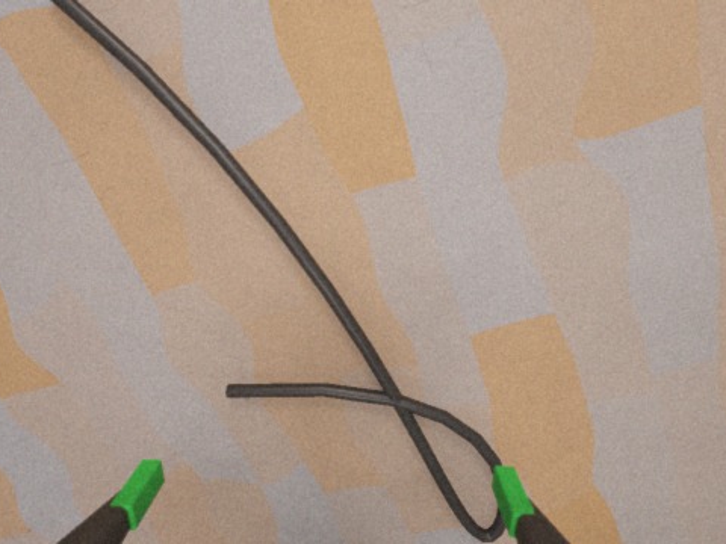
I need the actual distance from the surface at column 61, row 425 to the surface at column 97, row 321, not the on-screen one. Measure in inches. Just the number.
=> 2.7
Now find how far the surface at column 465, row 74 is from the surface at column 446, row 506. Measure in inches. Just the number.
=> 8.4
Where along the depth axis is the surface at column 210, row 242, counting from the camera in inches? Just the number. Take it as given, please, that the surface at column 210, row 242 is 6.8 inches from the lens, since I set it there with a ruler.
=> 6.8
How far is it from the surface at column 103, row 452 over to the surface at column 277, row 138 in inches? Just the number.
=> 7.5
